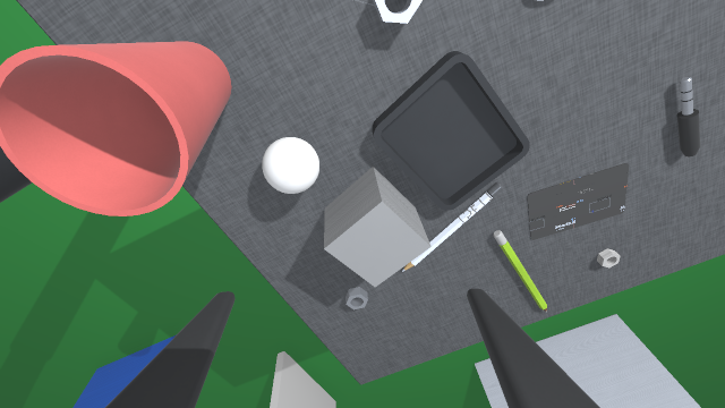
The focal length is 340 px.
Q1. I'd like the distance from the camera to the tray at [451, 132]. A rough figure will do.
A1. around 10 in

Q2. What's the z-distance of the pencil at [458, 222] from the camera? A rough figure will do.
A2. around 12 in

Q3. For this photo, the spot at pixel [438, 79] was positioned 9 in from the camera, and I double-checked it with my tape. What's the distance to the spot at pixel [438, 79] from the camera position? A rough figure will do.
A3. 9 in

